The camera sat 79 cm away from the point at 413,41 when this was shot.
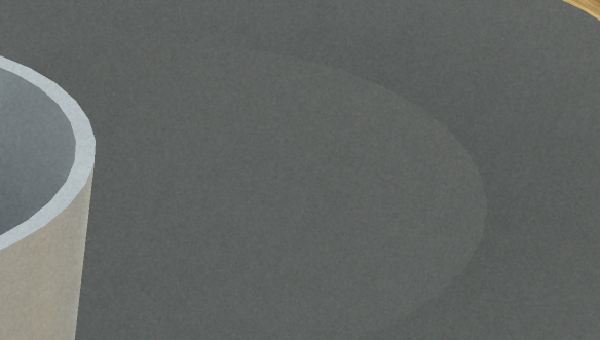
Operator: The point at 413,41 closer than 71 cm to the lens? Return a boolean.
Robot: False
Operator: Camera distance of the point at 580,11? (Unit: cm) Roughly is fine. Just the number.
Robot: 80
